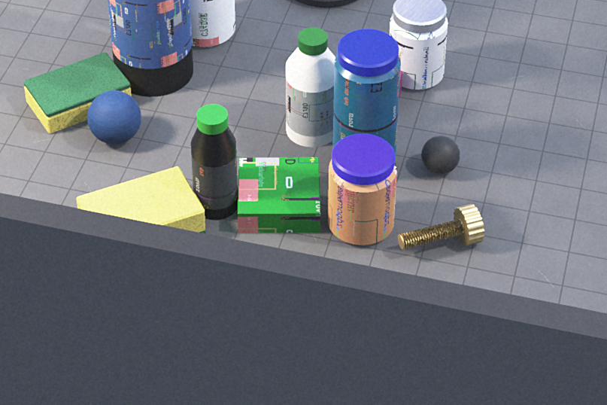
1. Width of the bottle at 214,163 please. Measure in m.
0.04
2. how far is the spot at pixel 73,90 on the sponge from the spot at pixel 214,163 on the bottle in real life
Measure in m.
0.23
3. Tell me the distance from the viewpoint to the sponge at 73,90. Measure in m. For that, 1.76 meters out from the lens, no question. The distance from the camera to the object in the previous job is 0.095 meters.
1.76
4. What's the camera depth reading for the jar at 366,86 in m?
1.6
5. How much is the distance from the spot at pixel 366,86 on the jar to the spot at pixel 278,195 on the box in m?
0.14
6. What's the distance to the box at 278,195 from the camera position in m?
1.63
